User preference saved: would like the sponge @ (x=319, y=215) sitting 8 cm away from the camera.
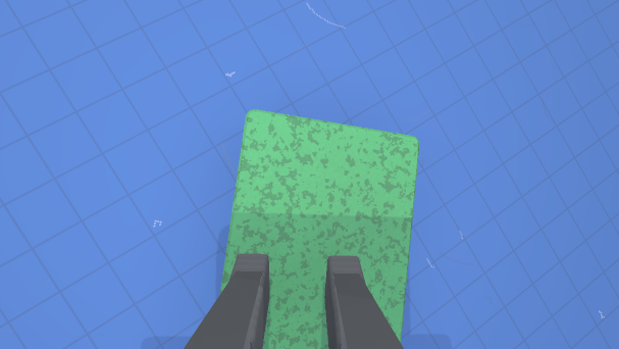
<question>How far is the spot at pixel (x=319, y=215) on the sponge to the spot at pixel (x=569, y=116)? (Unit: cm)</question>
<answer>15.5 cm or so.</answer>
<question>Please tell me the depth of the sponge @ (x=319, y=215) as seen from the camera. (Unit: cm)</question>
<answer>The camera is 10.2 cm from the sponge @ (x=319, y=215).</answer>
